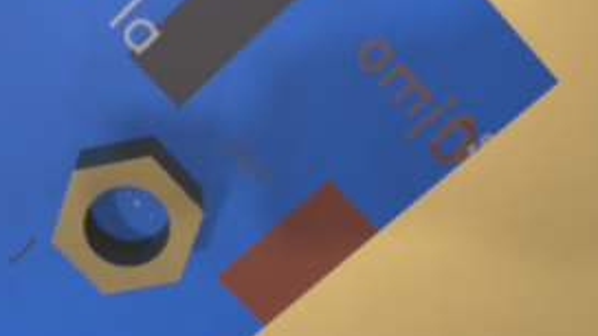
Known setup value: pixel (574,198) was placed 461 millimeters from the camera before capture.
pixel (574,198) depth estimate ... 461 millimeters
